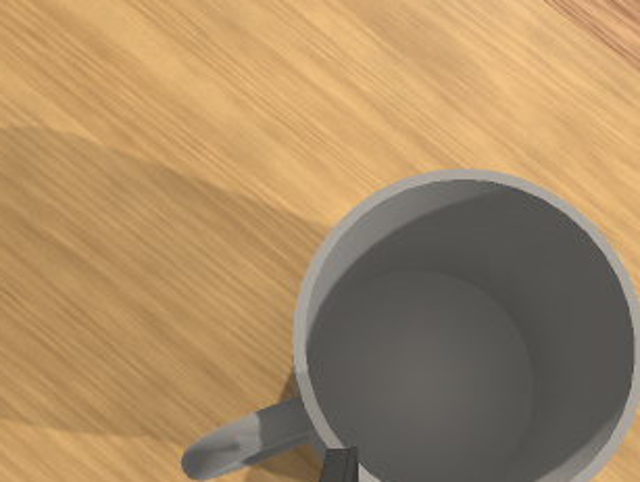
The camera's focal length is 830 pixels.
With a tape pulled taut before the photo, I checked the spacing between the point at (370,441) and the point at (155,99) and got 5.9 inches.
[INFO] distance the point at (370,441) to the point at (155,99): 5.9 inches
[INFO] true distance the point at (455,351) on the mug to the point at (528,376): 1.1 inches
